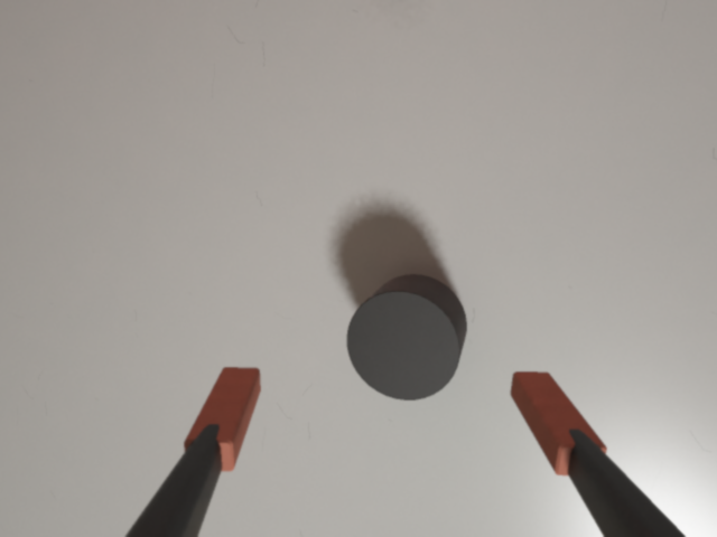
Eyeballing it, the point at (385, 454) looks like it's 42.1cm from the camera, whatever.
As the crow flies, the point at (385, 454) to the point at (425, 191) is 17.3cm.
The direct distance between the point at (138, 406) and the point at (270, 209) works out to 19.9cm.
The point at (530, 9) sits 23.6cm from the camera.
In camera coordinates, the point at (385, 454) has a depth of 31.2cm.
